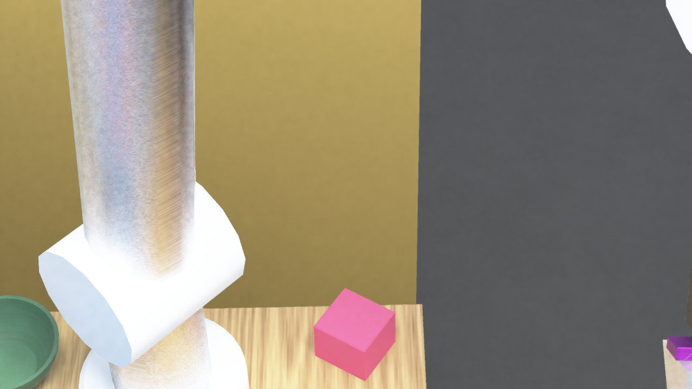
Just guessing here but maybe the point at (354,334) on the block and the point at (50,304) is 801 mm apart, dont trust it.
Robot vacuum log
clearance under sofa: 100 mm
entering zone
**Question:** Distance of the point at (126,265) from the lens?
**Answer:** approx. 1000 mm

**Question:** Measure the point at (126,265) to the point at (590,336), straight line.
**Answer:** approx. 1365 mm

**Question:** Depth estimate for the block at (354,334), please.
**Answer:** approx. 1169 mm

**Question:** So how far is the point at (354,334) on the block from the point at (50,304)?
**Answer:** approx. 629 mm

